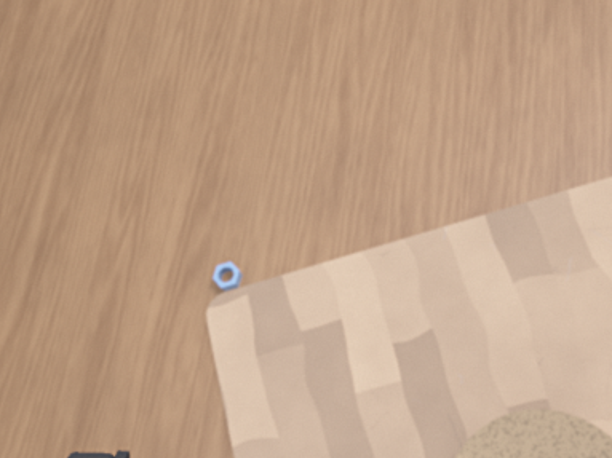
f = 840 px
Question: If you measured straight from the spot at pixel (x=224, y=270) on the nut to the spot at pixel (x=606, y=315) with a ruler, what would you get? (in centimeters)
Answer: It comes to 19.7 cm.

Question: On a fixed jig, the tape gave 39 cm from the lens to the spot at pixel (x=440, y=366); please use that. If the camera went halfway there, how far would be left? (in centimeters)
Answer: That comes to 19.5 cm.

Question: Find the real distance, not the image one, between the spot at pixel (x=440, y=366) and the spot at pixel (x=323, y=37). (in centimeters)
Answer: I get 19.9 cm.

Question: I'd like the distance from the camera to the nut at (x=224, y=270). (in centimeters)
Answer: 42.9 cm.

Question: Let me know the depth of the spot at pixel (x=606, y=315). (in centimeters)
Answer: 38.4 cm from the camera.

